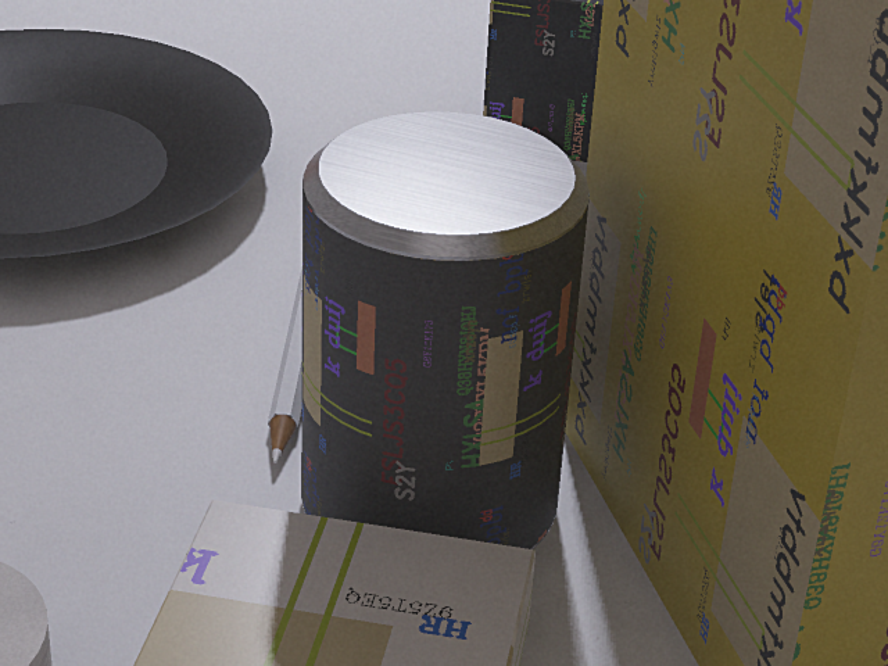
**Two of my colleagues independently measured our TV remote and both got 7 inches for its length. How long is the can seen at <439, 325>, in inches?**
4.4 inches.

